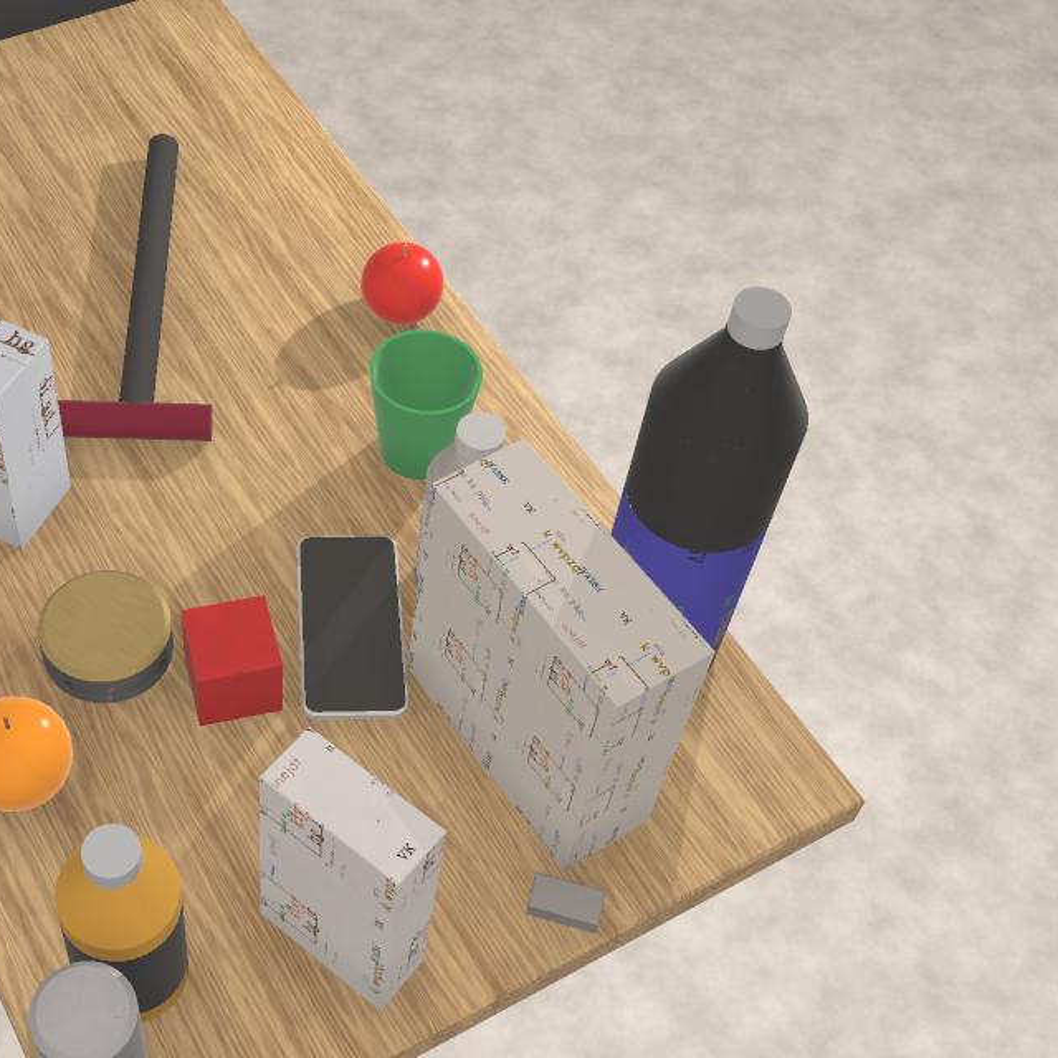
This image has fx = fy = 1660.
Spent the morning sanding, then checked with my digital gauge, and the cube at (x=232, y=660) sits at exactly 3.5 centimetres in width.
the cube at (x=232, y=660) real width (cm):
3.5
